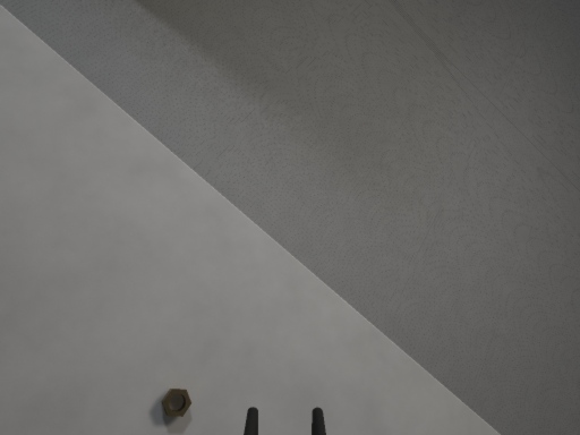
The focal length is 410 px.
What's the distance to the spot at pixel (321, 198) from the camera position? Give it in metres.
1.43

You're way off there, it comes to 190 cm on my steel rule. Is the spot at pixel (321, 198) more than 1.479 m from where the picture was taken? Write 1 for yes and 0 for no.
1

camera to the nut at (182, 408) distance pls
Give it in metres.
0.425

